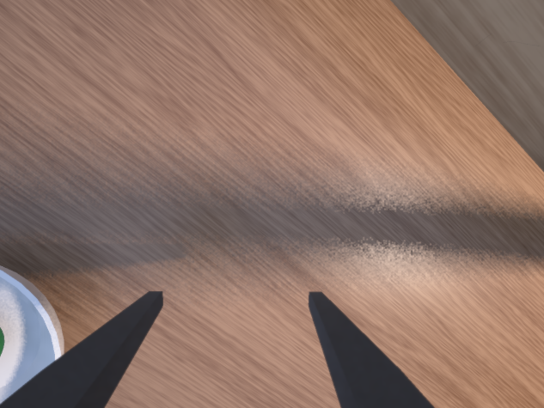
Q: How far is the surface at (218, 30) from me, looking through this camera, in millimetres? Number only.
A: 190
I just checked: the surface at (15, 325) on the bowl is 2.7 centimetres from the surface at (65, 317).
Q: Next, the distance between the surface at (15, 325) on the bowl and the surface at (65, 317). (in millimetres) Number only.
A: 27
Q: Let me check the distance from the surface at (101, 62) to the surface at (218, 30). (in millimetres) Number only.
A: 85
